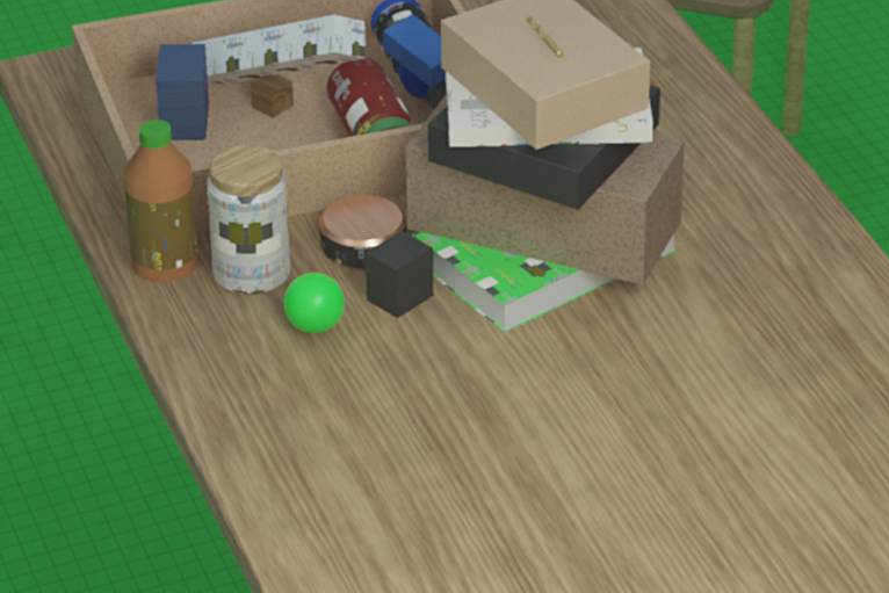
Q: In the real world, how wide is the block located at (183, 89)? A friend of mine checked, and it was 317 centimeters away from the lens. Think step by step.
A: Depth = 317.0 cm (from the question)
Opposite edges: (157, 92), (208, 92)
Size in pixels = 208 - 157 = 51 px
Focal length: about 3100 px
Real size = depth * size in pixels / focal length = 317.0 * 51 / 3100 = 5.2 cm
